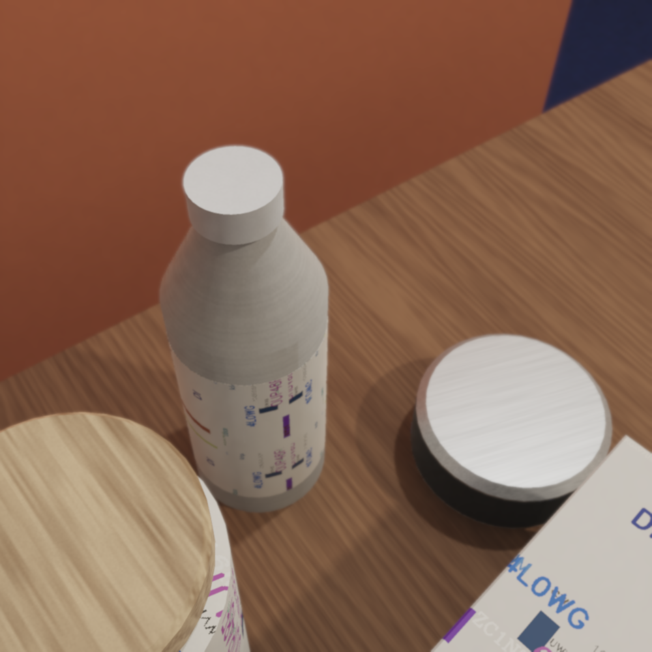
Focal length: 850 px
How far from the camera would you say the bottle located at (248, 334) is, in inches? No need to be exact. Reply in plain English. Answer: It's about 11 in away.
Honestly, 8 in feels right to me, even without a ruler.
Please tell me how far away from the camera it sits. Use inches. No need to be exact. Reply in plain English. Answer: Estimated at 11 in.
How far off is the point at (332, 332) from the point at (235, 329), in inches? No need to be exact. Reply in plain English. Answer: The distance is about 6 in.
